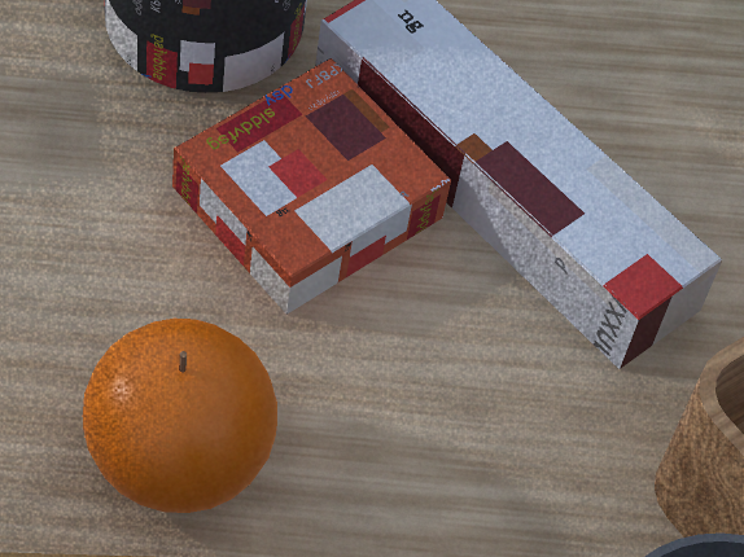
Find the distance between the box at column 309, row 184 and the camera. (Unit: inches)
33

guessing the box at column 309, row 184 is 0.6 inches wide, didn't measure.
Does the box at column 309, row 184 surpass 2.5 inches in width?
Yep.

